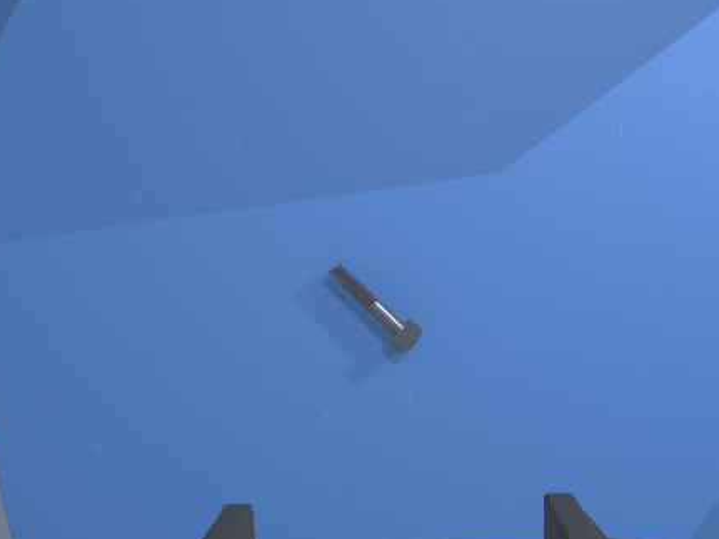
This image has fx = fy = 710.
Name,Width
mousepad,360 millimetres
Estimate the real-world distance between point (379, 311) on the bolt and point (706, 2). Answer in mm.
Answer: 275 millimetres.
